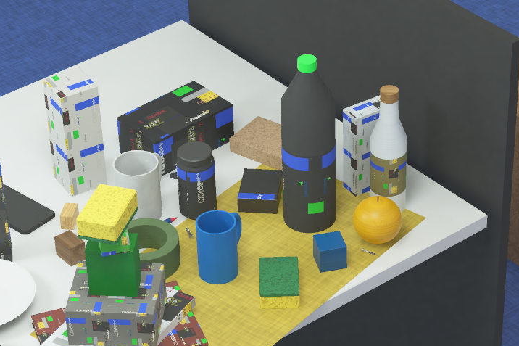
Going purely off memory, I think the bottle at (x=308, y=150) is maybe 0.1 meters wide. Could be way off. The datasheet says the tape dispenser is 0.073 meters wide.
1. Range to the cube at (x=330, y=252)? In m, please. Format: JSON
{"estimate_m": 2.91}
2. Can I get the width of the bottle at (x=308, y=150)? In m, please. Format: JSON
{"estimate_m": 0.09}
